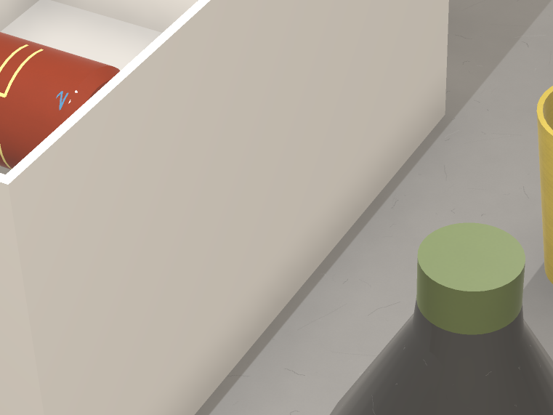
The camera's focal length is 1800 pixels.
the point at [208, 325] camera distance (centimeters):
87.8
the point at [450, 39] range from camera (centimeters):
115.4
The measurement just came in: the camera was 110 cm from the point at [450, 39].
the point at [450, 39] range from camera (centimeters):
110
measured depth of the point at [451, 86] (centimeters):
106.1
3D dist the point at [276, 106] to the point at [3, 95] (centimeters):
19
